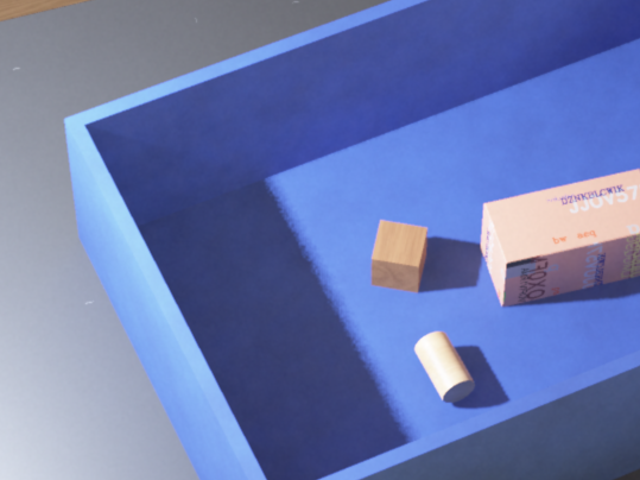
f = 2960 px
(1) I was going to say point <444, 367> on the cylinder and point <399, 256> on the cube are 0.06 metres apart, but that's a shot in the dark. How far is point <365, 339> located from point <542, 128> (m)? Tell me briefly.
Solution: A string stretched from point <365, 339> to point <542, 128> would measure 0.27 metres.
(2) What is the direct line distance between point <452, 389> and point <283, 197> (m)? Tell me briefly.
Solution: A straight line from point <452, 389> to point <283, 197> would be 0.25 metres long.
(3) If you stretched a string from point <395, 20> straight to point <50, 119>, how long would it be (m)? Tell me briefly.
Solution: The 3D distance between point <395, 20> and point <50, 119> comes to 0.34 metres.
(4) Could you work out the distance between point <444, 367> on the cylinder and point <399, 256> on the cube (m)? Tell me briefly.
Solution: Going straight from point <444, 367> on the cylinder to point <399, 256> on the cube covers 0.11 metres.
